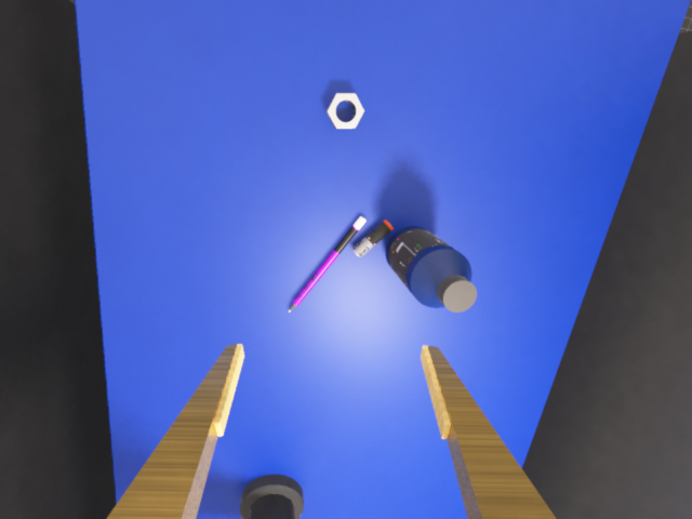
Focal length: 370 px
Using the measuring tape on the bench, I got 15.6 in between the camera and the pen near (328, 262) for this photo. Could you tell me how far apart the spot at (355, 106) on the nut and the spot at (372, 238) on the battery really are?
5.1 in

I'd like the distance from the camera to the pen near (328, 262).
15.6 in

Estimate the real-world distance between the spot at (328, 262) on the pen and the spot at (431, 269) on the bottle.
4.7 in

